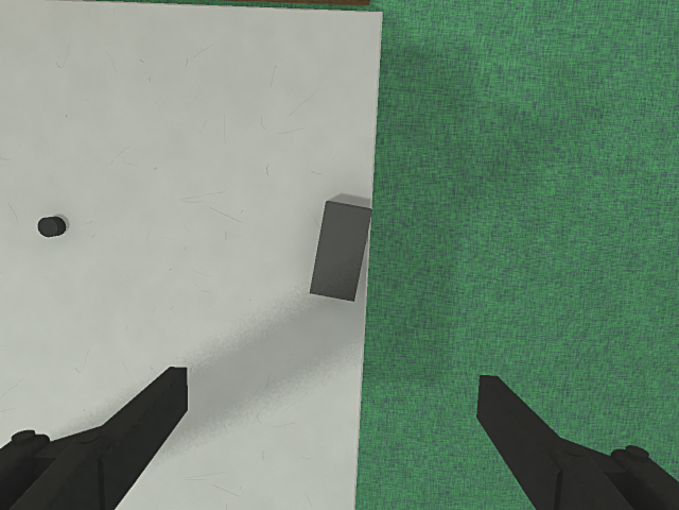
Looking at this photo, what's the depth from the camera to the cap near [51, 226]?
0.395m
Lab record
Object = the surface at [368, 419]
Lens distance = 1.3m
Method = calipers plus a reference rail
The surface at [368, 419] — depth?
1.3m
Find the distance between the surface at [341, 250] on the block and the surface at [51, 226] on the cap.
0.287m
